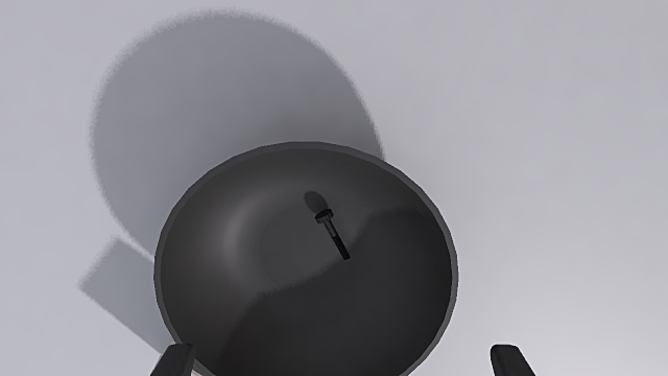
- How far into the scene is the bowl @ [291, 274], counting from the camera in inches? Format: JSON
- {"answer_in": 9.7}
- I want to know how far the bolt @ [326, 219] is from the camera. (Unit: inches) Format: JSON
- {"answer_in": 8.9}
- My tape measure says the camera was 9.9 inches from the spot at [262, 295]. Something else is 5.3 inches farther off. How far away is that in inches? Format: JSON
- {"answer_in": 15.2}
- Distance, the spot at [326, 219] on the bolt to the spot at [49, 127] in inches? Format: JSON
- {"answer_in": 5.7}
